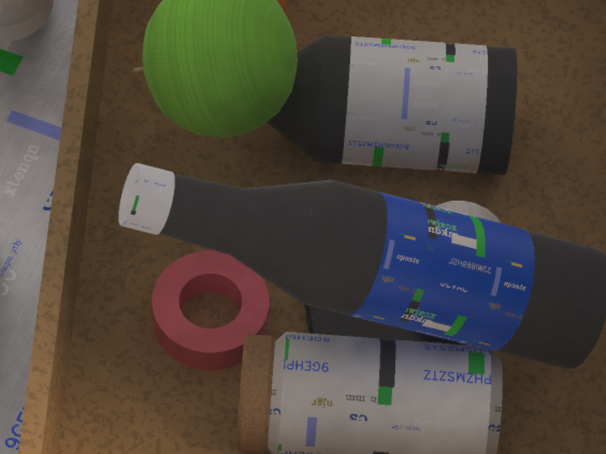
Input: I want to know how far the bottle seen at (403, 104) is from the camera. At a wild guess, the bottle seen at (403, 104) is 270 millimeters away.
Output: The bottle seen at (403, 104) sits about 1216 millimeters away.
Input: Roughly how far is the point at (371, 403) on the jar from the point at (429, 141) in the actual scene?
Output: Somewhere around 162 millimeters.
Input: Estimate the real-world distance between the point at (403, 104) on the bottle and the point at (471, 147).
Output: approx 42 millimeters
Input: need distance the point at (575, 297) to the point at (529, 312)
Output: Approximately 24 millimeters.
